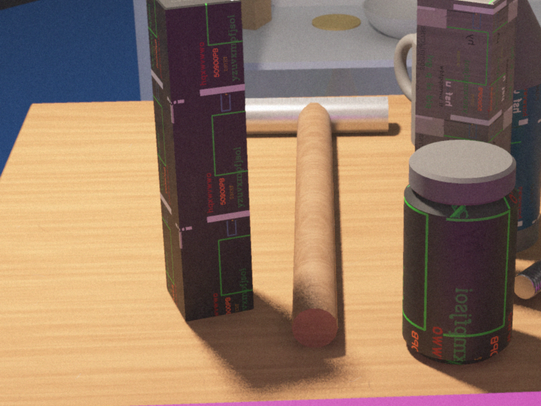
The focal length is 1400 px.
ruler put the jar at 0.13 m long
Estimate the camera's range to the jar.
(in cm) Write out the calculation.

Physical size ~ 13.0 cm (from the question)
Edges: (459, 364), (462, 140)
Apparent size = sqrt((462 - 459)**2 + (364 - 140)**2) = 224 px
Depth = focal length * physical size / apparent size = 1400 * 13.0 / 224 = 81.2 cm
